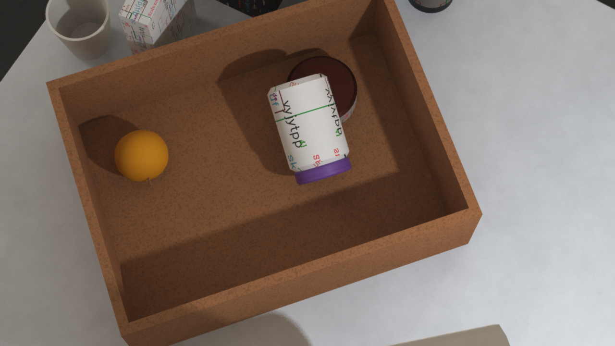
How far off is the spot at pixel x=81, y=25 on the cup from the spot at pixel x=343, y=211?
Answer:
approx 0.4 metres
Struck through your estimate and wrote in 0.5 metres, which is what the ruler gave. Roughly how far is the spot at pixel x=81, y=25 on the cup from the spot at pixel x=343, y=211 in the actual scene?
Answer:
You said it's 0.5 metres.
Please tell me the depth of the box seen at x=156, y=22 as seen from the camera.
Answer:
It's 1.6 metres away.
